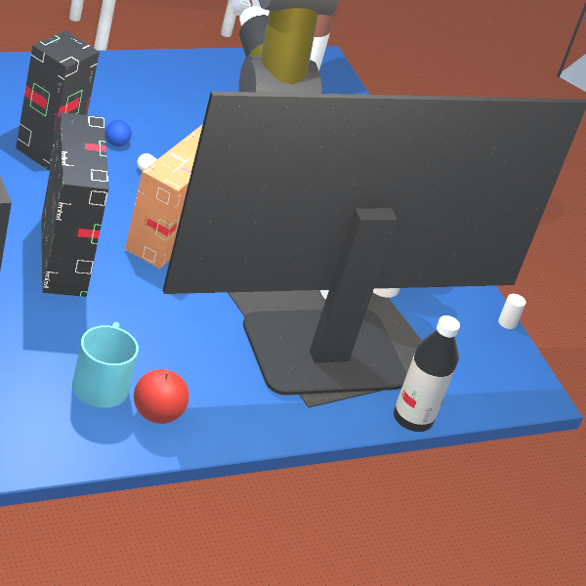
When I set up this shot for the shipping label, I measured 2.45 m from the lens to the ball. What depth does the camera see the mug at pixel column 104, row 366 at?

2.04 m

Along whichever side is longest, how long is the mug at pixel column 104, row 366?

0.1 m

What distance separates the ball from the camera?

2.45 m

